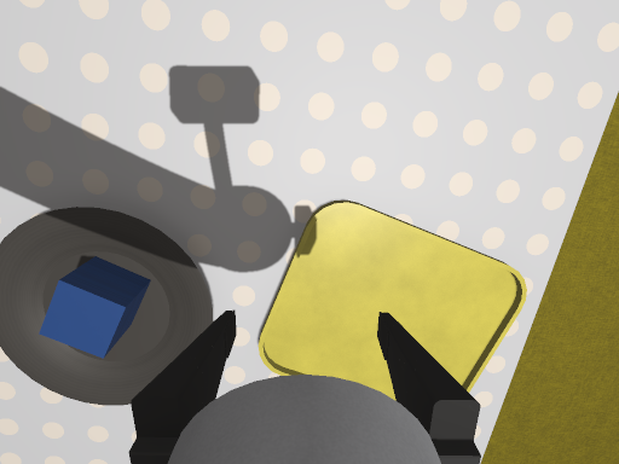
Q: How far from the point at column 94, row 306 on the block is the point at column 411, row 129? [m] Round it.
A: 0.31 m
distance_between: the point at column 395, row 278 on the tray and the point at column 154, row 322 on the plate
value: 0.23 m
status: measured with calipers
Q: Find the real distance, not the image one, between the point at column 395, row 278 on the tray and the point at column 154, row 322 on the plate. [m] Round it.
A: 0.23 m
